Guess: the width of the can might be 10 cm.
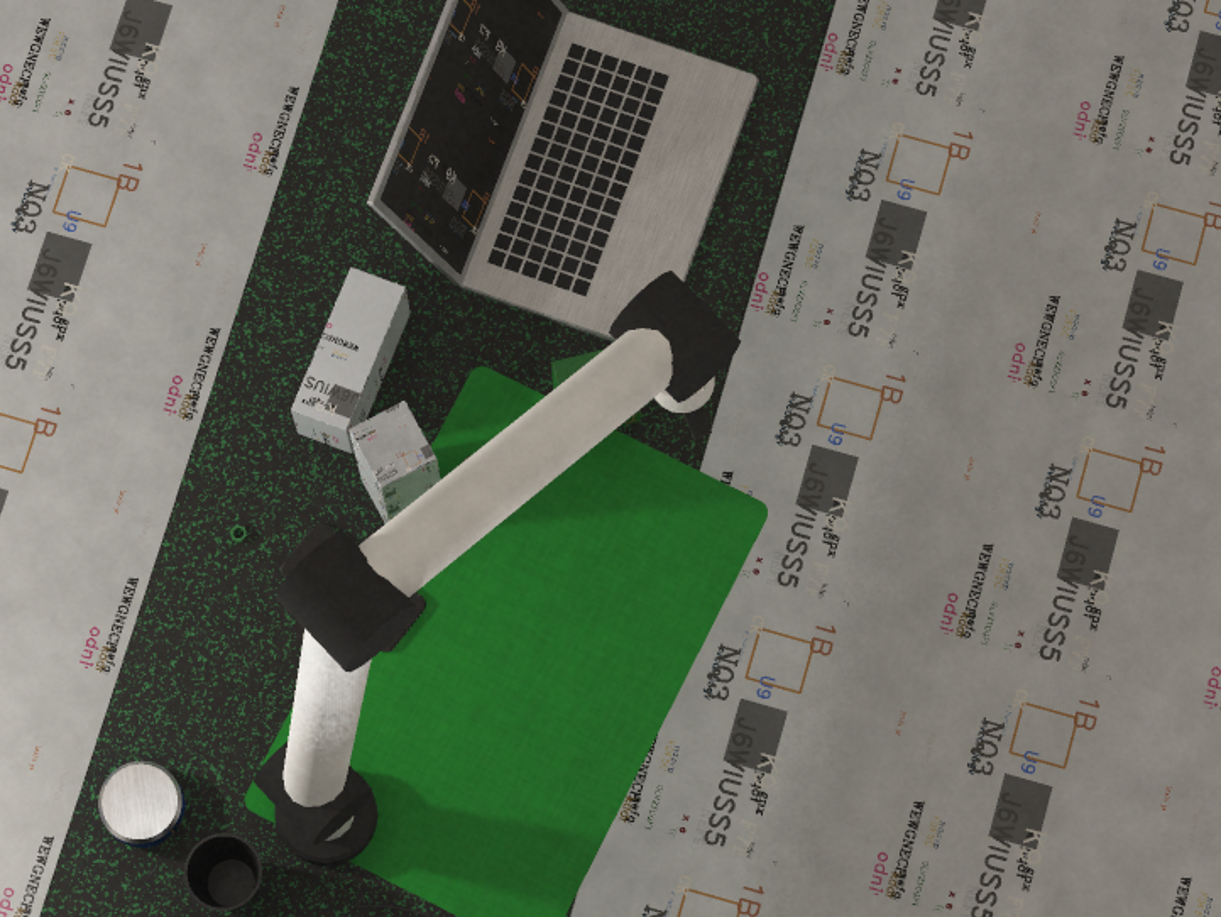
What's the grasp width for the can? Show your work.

Depth ≈ 353.9 cm
Endpoints: (98, 804), (183, 804)
Apparent size = 183 - 98 = 85 px
Focal length ≈ 3490 px
Real size = depth · apparent size / focal length = 353.9 · 85 / 3490 = 8.6 cm
